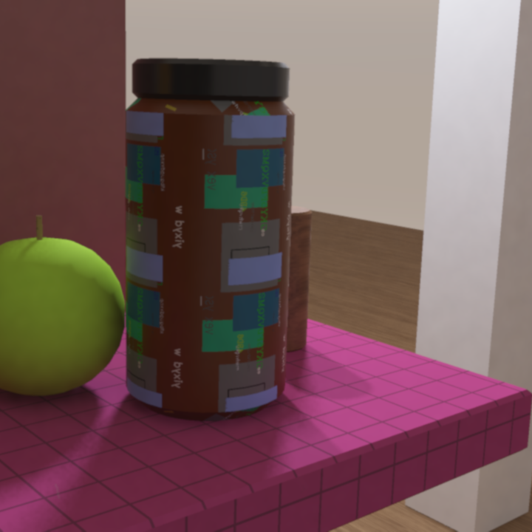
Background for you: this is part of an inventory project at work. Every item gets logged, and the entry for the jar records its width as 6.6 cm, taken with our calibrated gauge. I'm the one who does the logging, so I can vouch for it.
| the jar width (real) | 6.6 cm |
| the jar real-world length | 14 cm |
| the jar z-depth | 32.4 cm |
